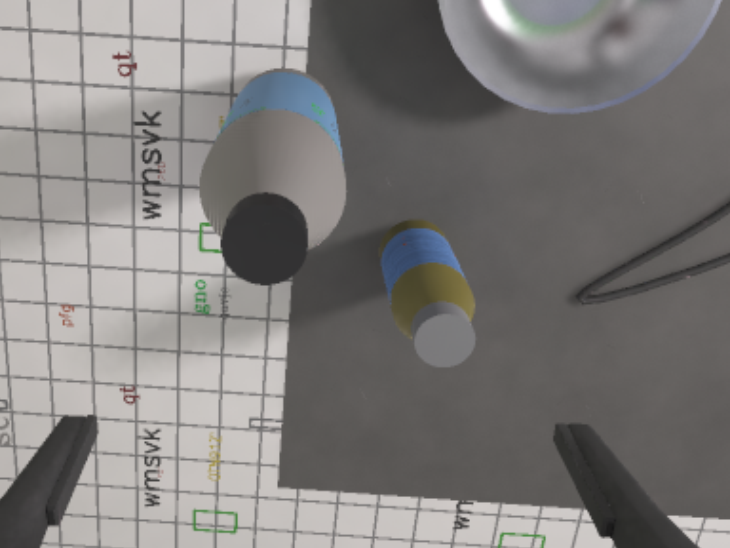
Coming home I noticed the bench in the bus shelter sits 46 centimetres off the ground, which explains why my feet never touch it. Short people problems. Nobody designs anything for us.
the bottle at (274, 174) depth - 25.9 centimetres
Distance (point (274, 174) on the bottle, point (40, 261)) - 25.8 centimetres
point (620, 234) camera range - 46.4 centimetres
